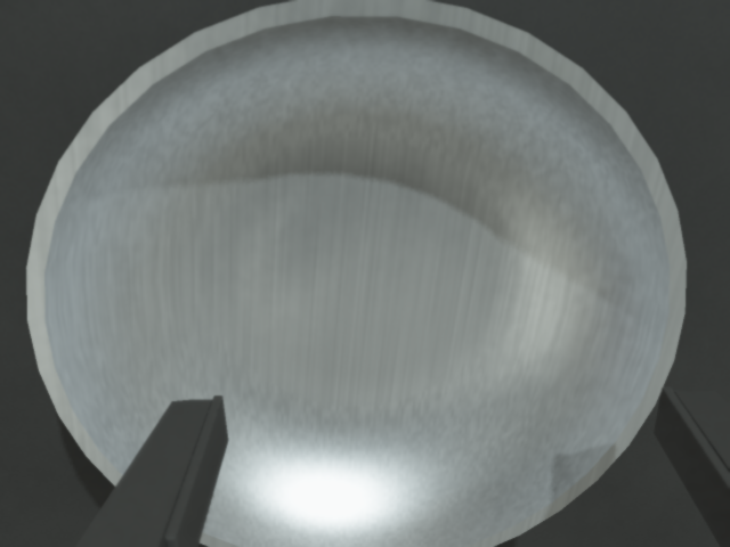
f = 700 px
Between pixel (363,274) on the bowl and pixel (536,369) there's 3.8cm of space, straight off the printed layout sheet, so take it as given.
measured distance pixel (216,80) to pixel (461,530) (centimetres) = 9.2
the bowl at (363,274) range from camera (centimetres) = 13
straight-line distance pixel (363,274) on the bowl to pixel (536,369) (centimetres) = 3.8
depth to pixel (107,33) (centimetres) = 11.3
